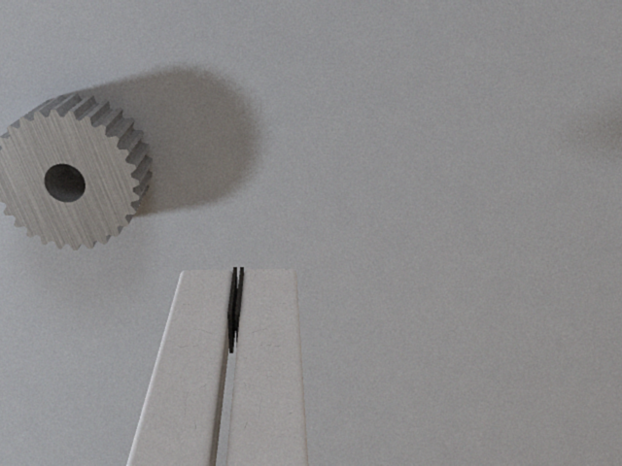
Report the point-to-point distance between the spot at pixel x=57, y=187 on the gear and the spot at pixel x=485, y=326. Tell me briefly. Roughly 15.8 cm in a straight line.
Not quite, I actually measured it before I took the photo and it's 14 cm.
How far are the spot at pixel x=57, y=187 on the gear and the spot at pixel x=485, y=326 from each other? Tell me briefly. From what you told me, 14 cm.
